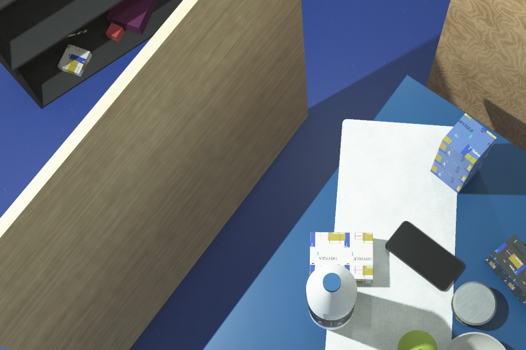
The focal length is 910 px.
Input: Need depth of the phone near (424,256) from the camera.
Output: 1.8m.
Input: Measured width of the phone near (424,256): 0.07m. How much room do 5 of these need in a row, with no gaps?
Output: 0.35m.
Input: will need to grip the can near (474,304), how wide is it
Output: 0.08m.
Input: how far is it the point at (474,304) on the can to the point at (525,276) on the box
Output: 0.11m.
